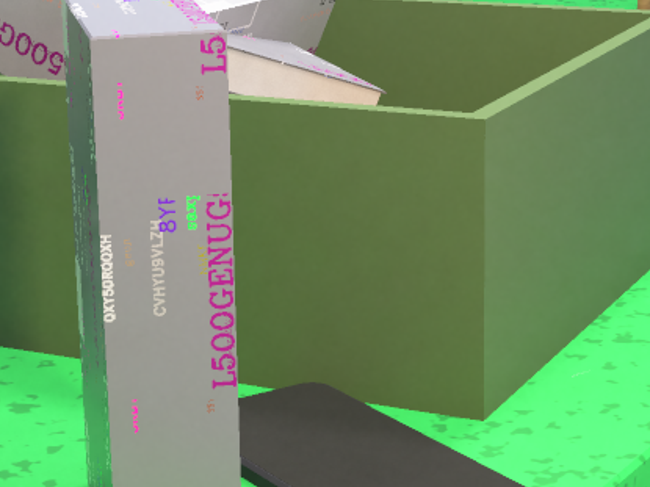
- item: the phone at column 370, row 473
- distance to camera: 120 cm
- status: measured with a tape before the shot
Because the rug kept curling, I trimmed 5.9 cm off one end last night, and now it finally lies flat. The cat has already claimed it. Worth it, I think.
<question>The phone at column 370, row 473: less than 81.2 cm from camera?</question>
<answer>No.</answer>
